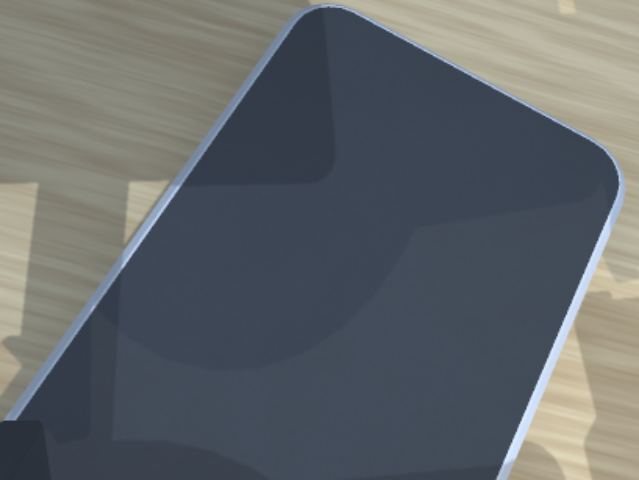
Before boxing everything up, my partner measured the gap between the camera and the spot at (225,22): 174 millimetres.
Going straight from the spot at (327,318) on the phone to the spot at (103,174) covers 49 millimetres.
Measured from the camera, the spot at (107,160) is 160 millimetres away.
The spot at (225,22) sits 174 millimetres from the camera.
